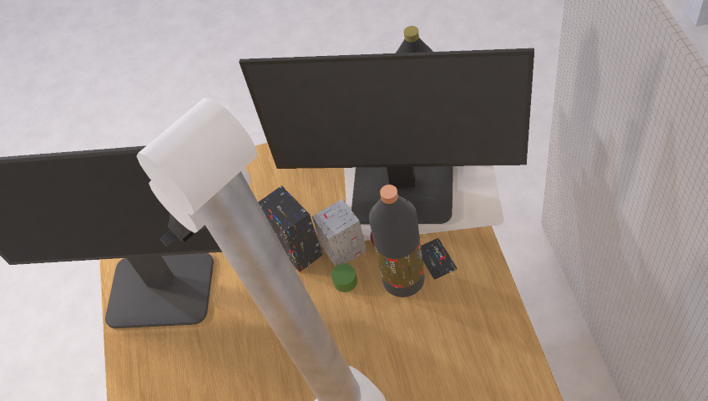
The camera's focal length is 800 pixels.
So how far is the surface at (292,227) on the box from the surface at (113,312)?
Between the surface at (292,227) on the box and the surface at (113,312), the distance is 0.44m.
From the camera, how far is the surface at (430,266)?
The depth of the surface at (430,266) is 1.65m.
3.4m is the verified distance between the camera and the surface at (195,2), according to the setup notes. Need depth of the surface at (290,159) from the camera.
The distance between the lens and the surface at (290,159) is 1.71m.
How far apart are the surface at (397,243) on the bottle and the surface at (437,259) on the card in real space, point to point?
Between the surface at (397,243) on the bottle and the surface at (437,259) on the card, the distance is 0.23m.
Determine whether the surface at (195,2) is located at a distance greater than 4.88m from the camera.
no
